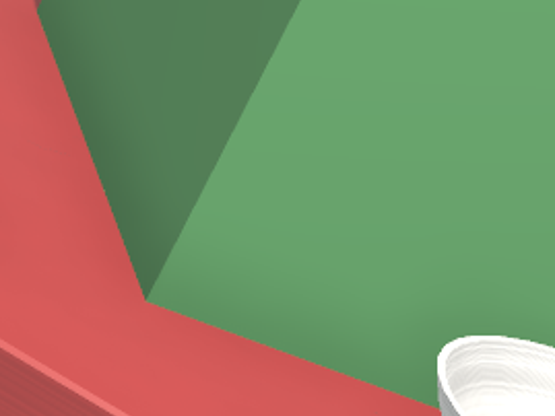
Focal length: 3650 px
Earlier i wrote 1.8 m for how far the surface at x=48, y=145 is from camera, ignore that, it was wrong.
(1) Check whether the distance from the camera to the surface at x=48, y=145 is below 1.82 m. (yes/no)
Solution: Yes
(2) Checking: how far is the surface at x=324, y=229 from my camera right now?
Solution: 1.37 m
